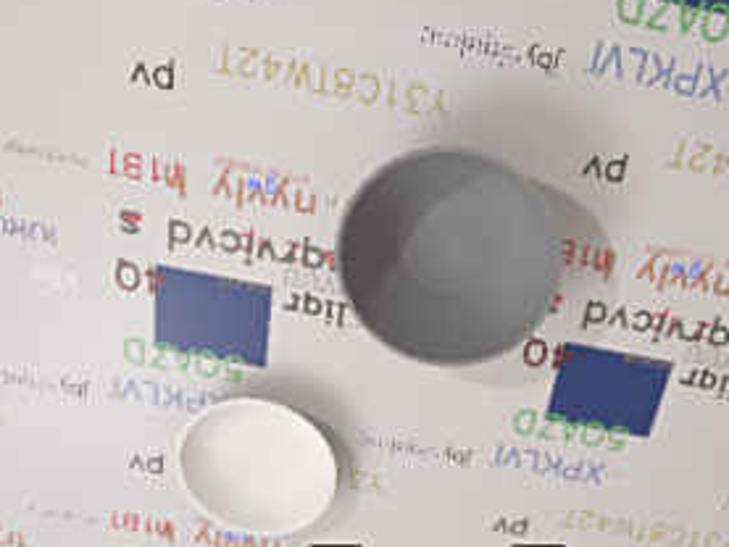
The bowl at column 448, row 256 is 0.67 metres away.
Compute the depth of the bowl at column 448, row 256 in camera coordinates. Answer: 0.67 metres
